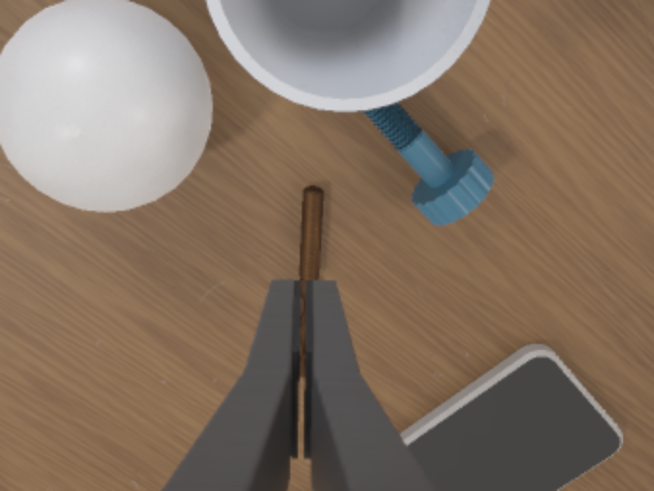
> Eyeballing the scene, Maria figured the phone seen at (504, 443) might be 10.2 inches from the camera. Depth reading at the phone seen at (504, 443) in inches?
About 11.4 inches.
